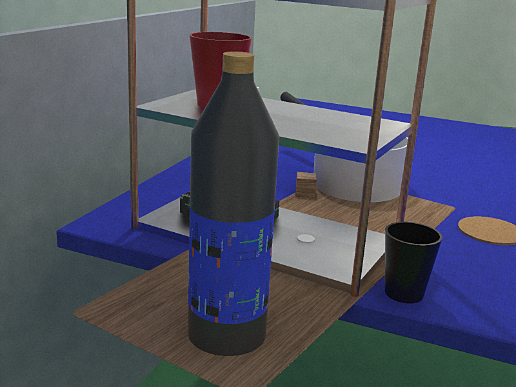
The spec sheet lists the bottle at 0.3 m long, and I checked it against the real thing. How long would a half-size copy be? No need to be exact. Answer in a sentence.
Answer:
Going by the figure you gave, it's 0.15 m.
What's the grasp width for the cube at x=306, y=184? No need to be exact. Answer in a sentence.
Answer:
Measured across, the cube at x=306, y=184 comes to 0.03 m.
